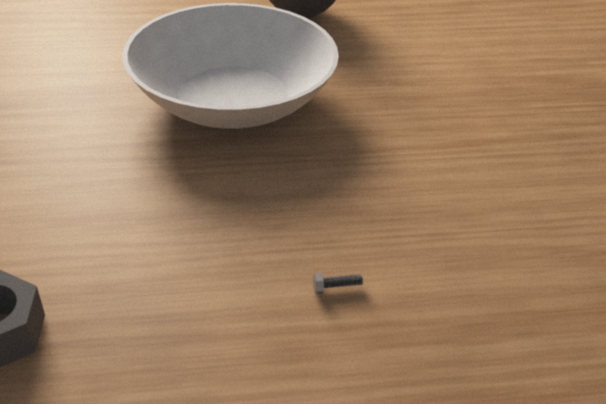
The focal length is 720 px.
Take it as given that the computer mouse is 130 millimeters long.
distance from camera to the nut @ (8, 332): 313 millimeters.
